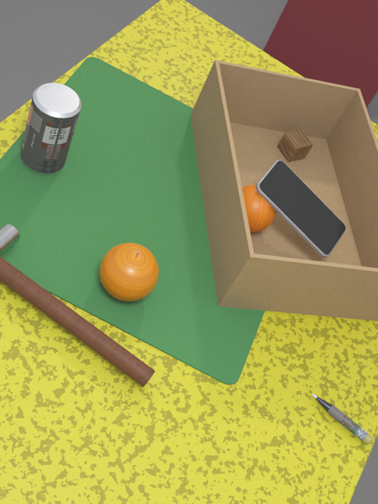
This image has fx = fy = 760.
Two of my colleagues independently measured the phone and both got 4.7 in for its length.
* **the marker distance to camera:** 31.1 in
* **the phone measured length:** 4.7 in
